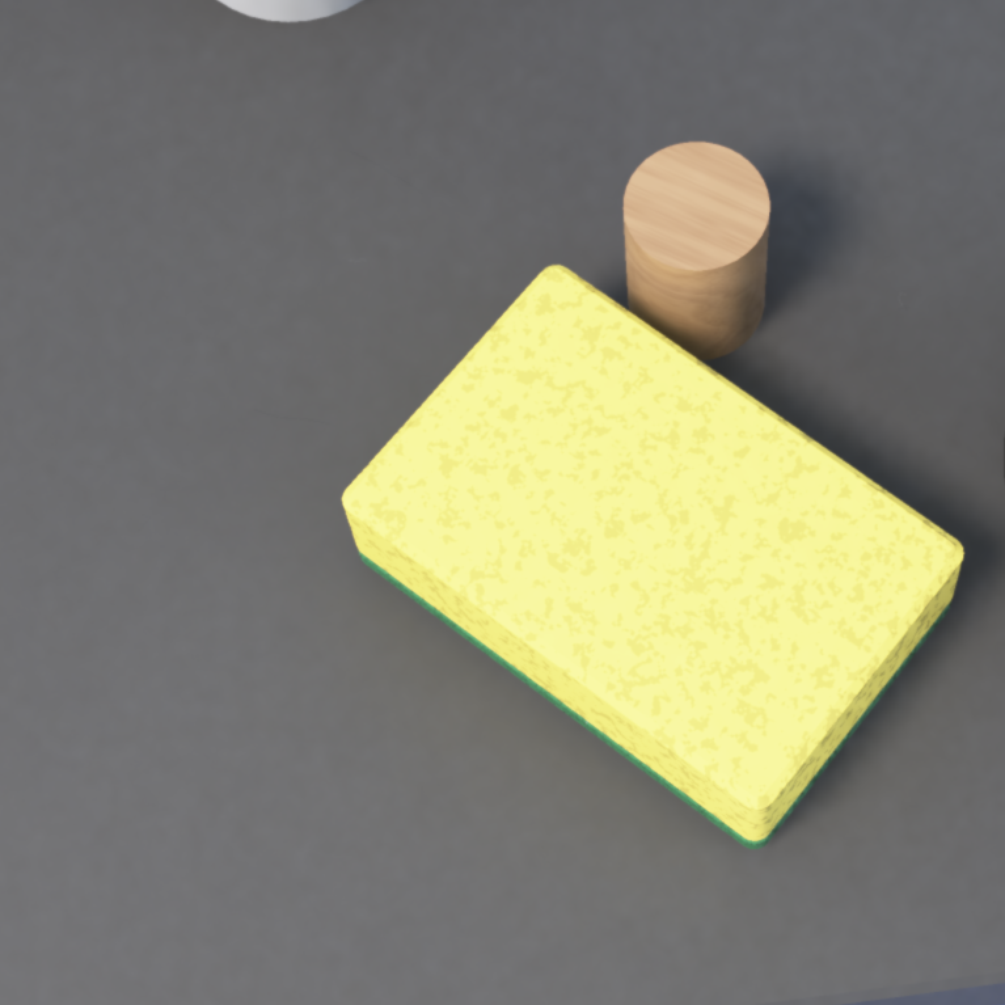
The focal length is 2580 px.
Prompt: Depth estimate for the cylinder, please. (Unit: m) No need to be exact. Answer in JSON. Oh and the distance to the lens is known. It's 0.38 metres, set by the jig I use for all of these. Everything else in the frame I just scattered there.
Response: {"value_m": 0.38}

